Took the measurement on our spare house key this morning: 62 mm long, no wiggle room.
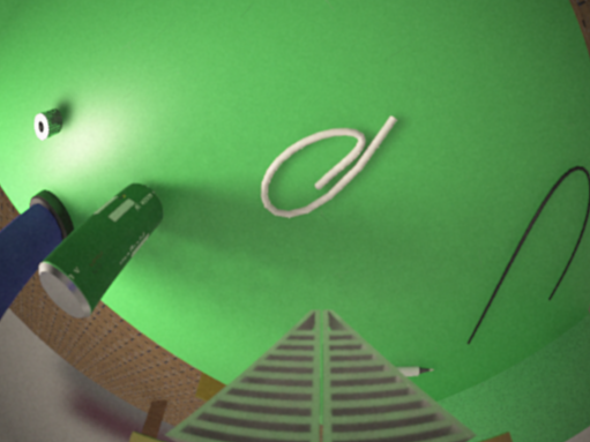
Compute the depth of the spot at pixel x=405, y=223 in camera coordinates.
236 mm
